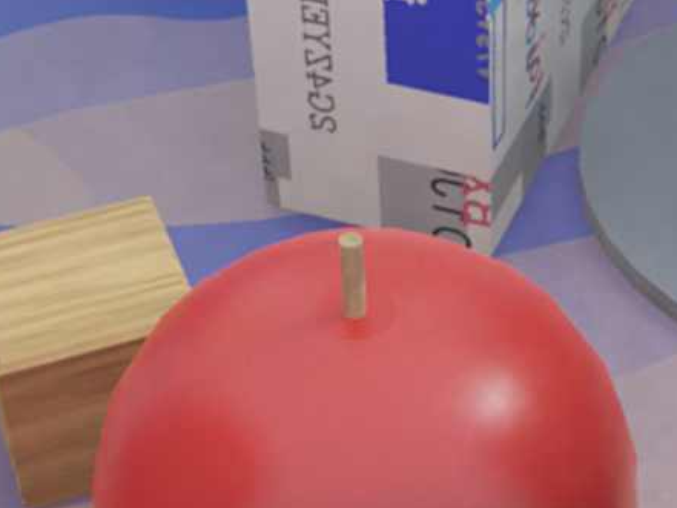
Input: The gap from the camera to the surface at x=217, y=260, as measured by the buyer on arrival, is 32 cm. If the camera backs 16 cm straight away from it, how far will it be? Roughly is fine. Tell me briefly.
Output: Going by the figure you gave, it's 48 cm.
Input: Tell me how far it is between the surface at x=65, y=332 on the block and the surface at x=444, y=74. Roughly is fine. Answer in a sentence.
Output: A straight line from the surface at x=65, y=332 on the block to the surface at x=444, y=74 would be 7 cm long.
